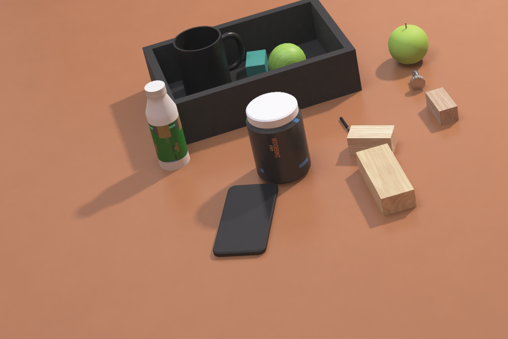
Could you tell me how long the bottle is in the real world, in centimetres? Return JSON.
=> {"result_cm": 14}
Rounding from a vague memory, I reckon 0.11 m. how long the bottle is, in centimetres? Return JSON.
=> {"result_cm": 14}
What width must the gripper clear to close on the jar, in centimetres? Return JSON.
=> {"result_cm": 8}
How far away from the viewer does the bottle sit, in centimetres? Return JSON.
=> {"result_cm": 183}
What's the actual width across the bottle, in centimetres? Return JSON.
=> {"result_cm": 4}
